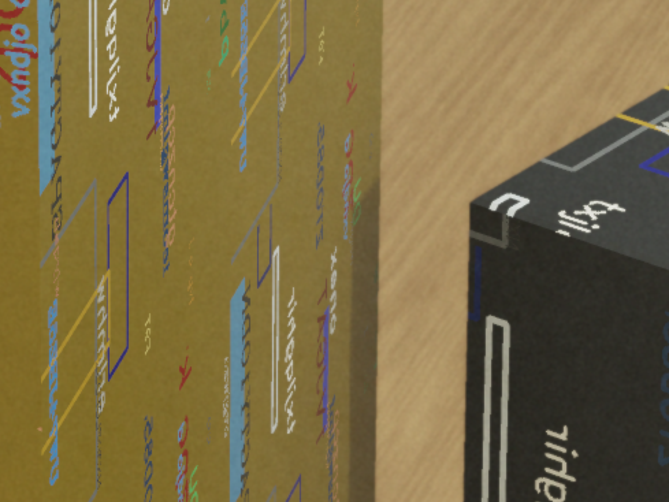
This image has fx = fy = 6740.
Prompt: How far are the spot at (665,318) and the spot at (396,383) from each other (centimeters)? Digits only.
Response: 197.1

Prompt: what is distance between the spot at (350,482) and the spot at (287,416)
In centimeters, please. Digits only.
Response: 5.3

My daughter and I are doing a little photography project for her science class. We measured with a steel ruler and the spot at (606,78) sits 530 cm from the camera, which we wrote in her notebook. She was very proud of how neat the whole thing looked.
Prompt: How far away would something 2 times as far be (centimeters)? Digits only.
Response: 1060

